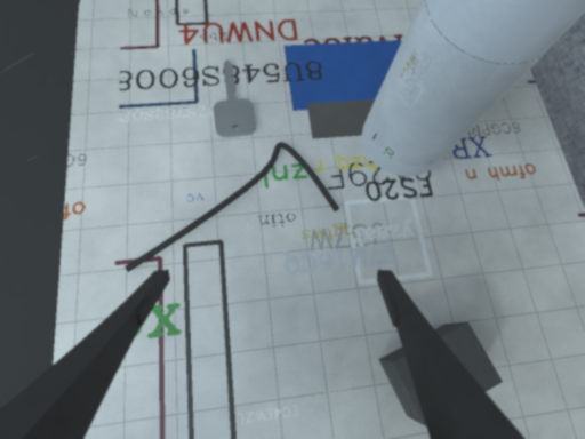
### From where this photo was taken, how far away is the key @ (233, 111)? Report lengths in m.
About 0.234 metres.

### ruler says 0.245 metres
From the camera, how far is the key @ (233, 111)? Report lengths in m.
It's 0.245 metres away.

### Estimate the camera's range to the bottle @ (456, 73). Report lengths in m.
0.153 metres from the camera.

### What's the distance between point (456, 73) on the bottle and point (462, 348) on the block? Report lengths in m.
I get 0.132 metres.

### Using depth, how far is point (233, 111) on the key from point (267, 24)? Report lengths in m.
0.083 metres

